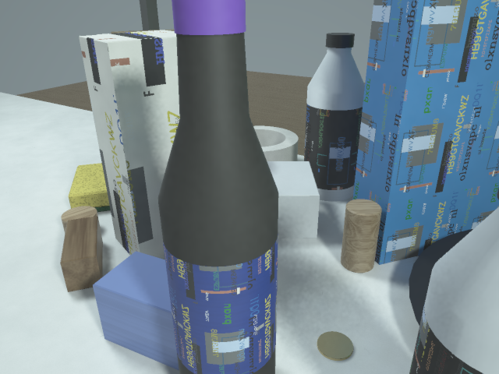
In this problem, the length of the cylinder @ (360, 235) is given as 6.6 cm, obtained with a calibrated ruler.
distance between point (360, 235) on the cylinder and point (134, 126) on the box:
20.9 cm
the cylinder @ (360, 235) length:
6.6 cm
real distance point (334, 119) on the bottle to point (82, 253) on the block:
29 cm
